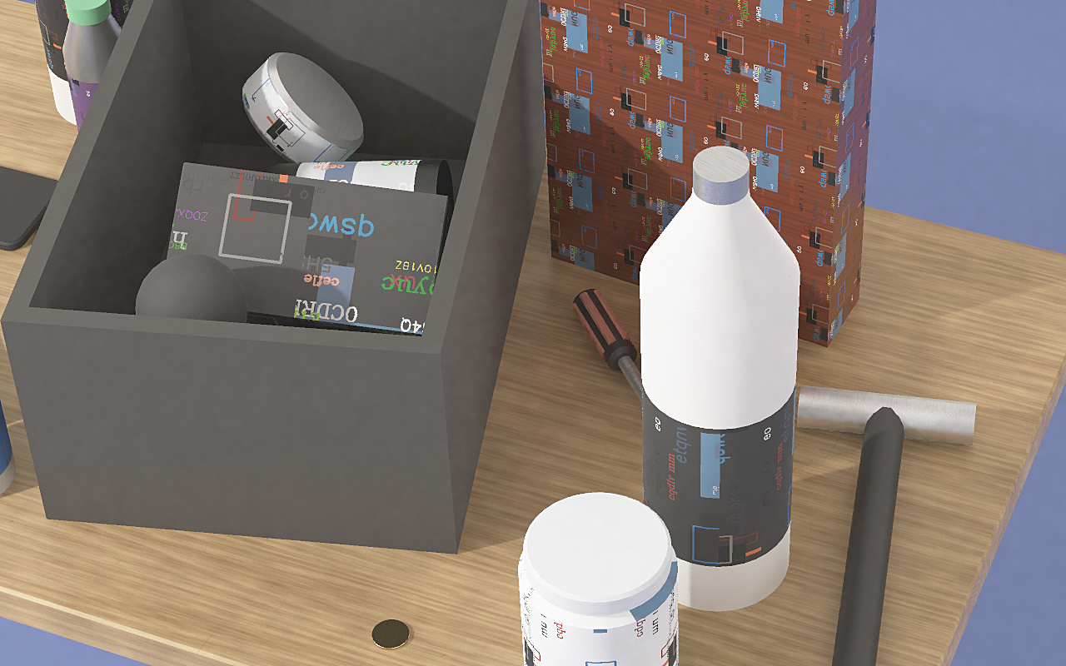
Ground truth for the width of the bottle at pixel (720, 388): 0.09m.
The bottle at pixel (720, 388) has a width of 0.09m.
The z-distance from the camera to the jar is 1.57m.
